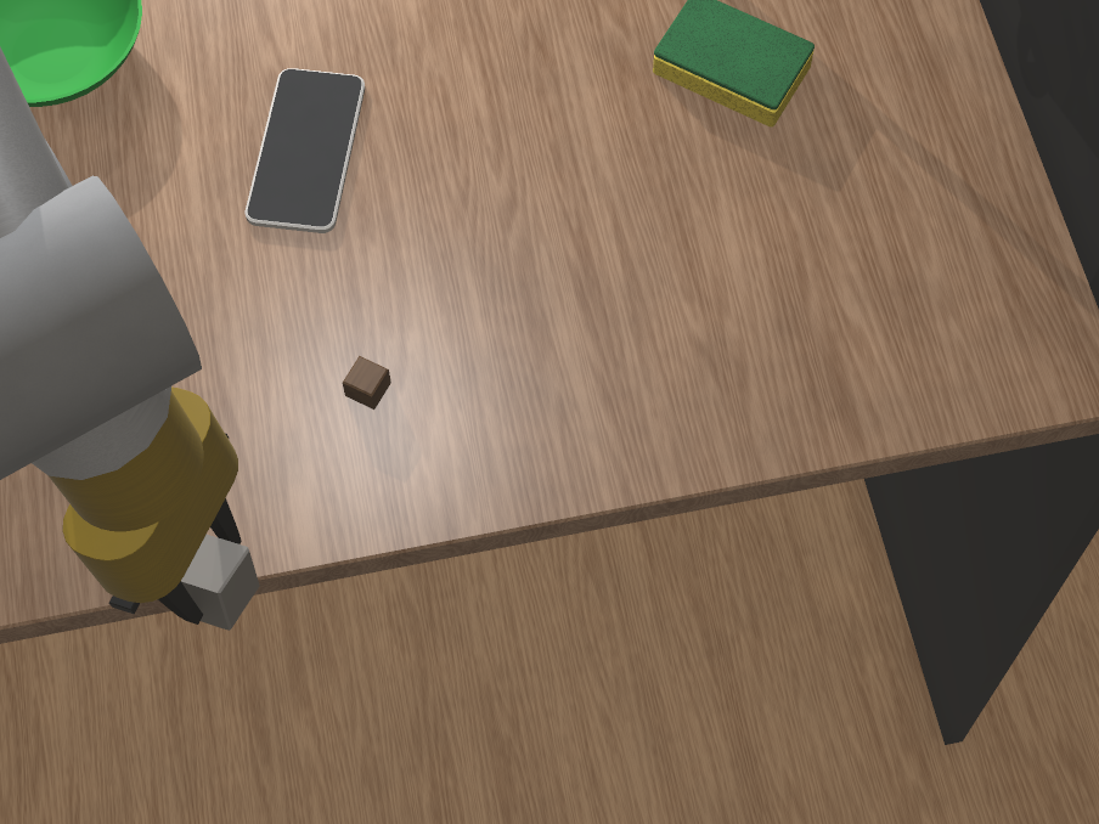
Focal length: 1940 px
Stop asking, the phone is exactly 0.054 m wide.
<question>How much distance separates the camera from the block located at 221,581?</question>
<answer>0.827 m</answer>
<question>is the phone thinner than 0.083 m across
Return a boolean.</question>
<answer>true</answer>
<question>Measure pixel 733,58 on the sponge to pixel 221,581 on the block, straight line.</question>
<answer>0.496 m</answer>
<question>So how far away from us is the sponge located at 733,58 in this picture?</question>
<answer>1.167 m</answer>
